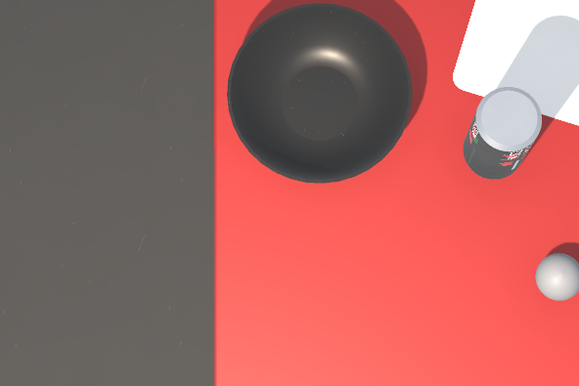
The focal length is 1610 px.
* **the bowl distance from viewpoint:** 142 centimeters
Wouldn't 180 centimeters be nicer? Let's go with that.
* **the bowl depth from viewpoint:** 142 centimeters
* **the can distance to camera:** 128 centimeters
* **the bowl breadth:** 16 centimeters
